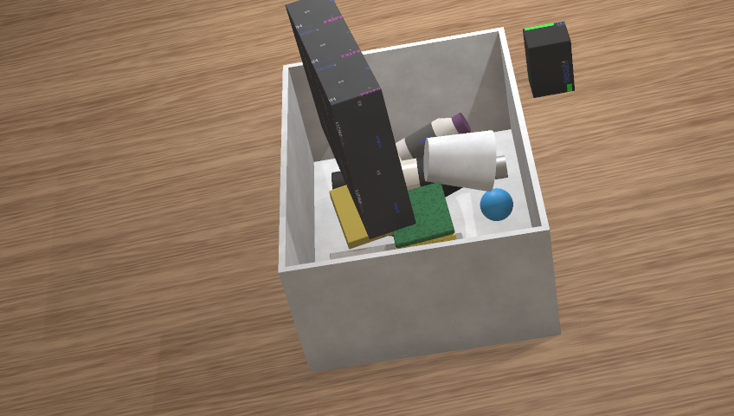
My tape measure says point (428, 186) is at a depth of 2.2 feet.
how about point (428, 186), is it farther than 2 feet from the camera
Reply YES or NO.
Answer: YES
